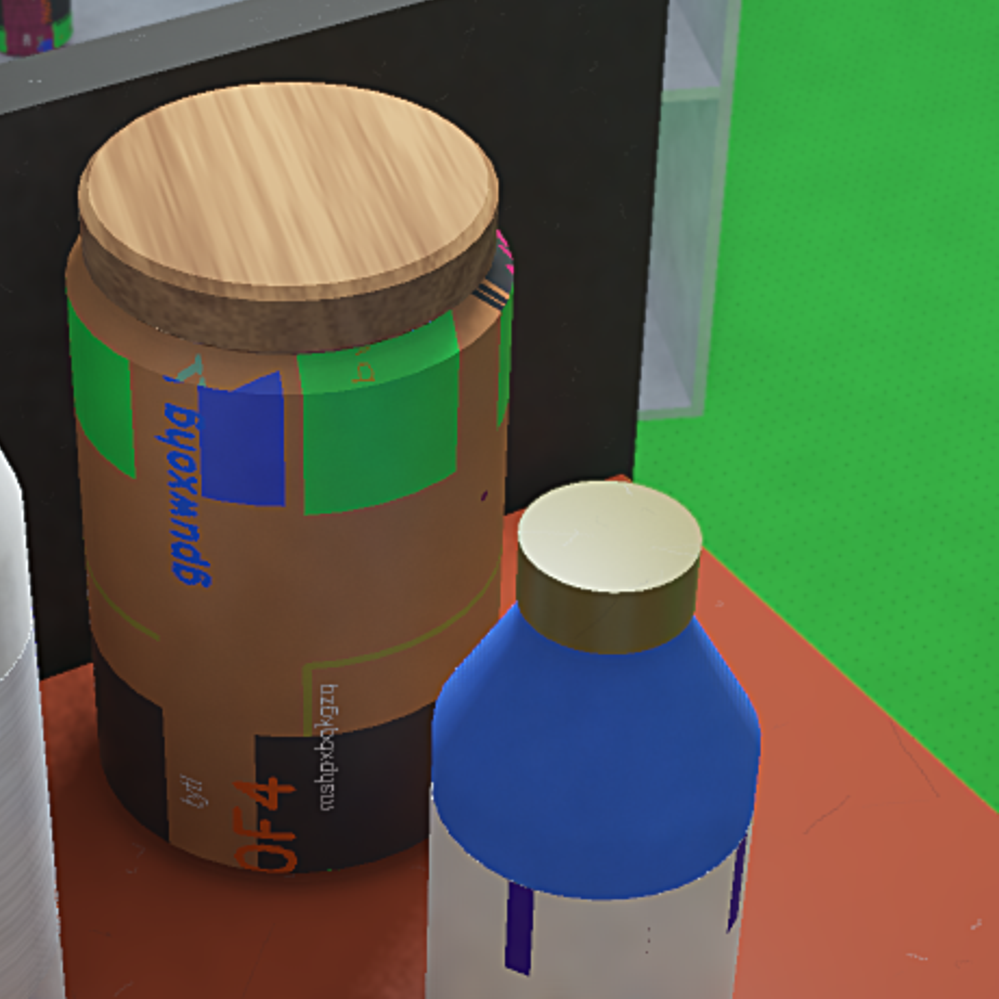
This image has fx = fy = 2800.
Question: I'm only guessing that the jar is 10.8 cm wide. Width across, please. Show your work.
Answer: Depth ≈ 55.5 cm
Edge pixels: (81, 477), (503, 477)
Apparent size = 503 - 81 = 422 px
Real size = depth * apparent size / focal length = 55.5 * 422 / 2800 = 8.4 cm
